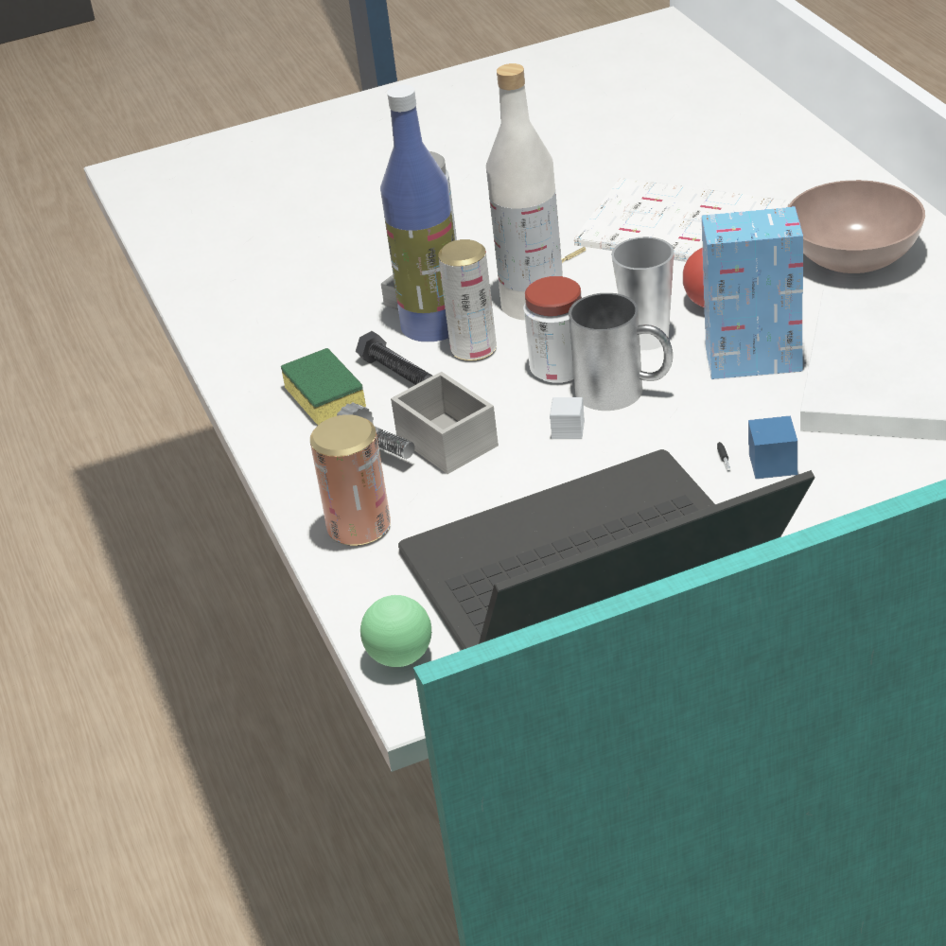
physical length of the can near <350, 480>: 13 centimetres
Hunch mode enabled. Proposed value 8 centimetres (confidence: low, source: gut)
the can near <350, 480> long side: 13 centimetres
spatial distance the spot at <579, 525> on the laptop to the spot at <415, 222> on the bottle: 43 centimetres
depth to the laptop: 187 centimetres
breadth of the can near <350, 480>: 6 centimetres
